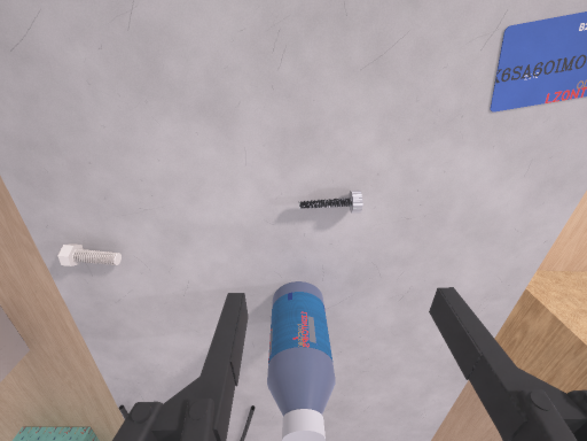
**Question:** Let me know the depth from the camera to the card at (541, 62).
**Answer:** about 7 inches

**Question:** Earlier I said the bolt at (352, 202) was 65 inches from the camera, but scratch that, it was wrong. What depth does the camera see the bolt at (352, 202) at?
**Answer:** about 9 inches

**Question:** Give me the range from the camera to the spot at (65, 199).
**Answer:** about 9 inches

